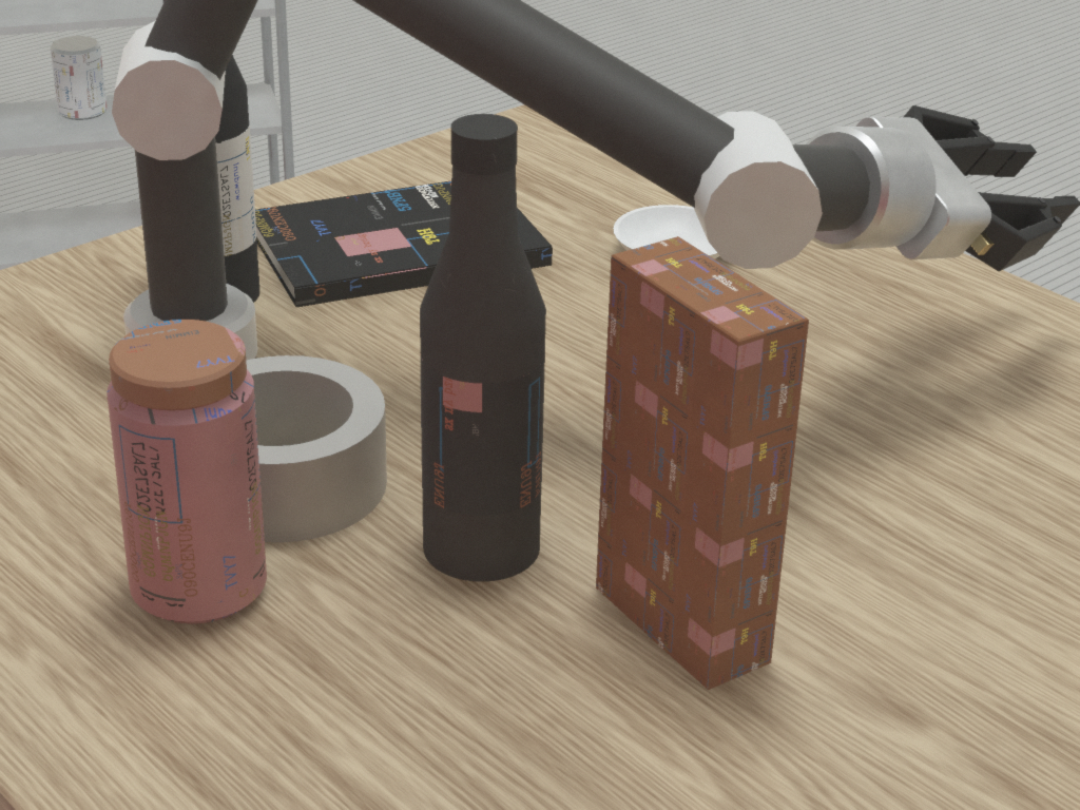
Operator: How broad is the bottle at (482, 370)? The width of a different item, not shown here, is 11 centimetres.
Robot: approximately 5.9 centimetres
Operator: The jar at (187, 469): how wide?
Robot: approximately 6.5 centimetres
